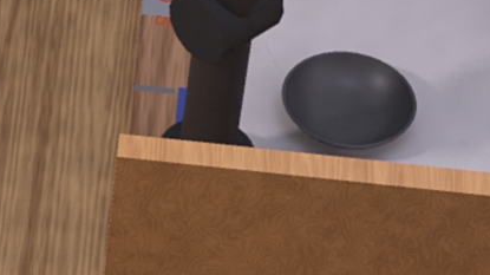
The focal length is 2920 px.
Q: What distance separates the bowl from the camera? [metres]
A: I'd say 2.5 m.
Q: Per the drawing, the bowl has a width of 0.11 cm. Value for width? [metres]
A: That 0.11 cm doesn't fit this picture. I'd estimate 0.11 m.
